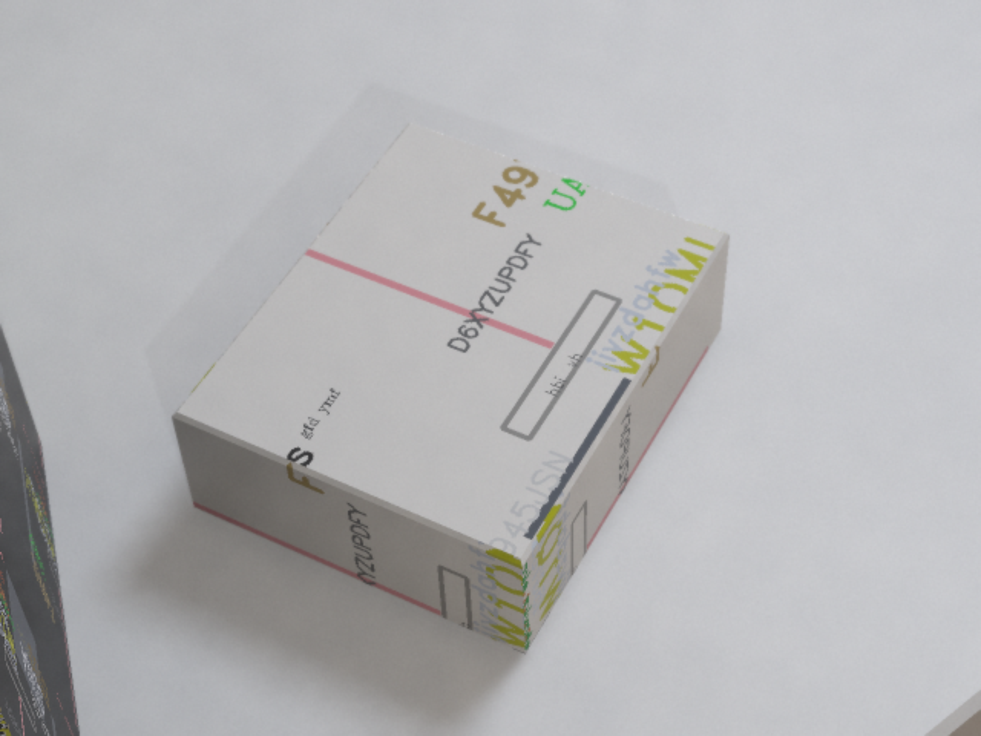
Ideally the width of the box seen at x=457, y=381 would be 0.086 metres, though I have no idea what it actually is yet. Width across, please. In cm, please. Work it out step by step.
Depth: about 34.9 cm
Edge pixels: (291, 268), (631, 473)
Apparent size = sqrt((631 - 291)^2 + (473 - 268)^2) = 397 px
Focal length: about 1920 px
True size = depth * apparent size / focal length = 34.9 * 397 / 1920 = 7.2 cm
